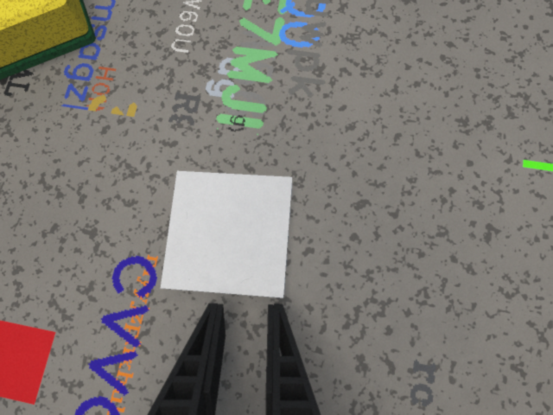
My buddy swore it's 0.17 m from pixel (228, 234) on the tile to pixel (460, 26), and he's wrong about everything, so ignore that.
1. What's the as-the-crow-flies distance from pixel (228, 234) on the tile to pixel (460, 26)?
About 0.141 m
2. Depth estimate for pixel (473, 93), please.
About 0.18 m
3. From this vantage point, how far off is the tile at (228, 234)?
About 0.168 m
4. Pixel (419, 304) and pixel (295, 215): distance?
About 0.06 m
